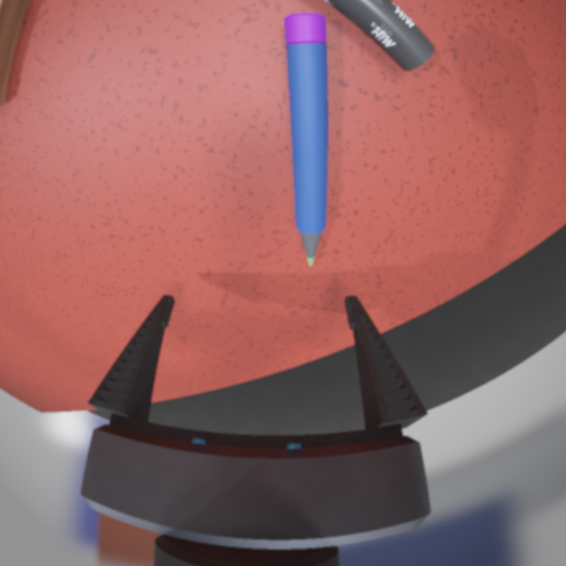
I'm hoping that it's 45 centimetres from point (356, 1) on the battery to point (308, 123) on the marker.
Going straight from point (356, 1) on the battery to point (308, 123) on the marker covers 5 centimetres.
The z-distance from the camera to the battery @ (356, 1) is 5 centimetres.
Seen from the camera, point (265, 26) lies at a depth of 7 centimetres.
